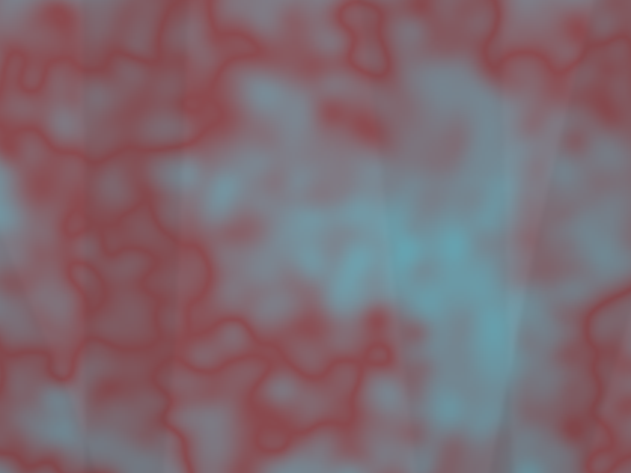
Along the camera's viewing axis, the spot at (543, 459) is 4.9 in out.
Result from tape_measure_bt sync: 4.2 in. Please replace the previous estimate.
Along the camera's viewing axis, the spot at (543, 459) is 4.2 in out.
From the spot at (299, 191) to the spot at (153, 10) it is 0.9 in.
